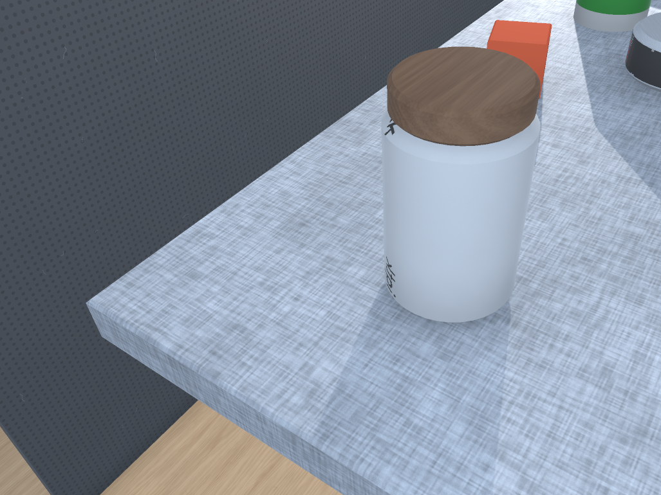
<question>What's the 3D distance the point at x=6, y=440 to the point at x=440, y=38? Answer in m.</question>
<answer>1.096</answer>
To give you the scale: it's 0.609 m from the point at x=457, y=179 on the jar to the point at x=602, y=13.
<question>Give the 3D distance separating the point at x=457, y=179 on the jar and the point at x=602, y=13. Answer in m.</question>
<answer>0.609</answer>
